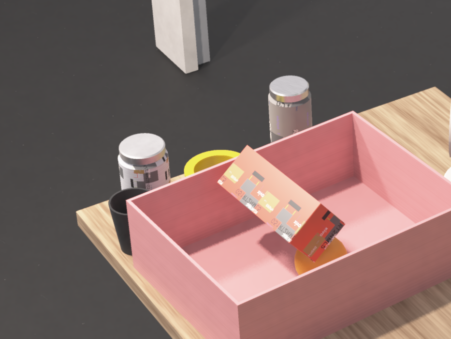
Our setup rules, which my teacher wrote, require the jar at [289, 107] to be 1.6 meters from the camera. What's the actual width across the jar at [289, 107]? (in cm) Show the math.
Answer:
Distance ≈ 257.6 cm
Edge pixels: (268, 110), (310, 107)
Size in the image = √((310 - 268)² + (110 - 107)²) = 42 px
Focal length ≈ 1640 px
Physical size = distance · size in the image / focal length = 257.6 · 42 / 1640 = 6.6 cm
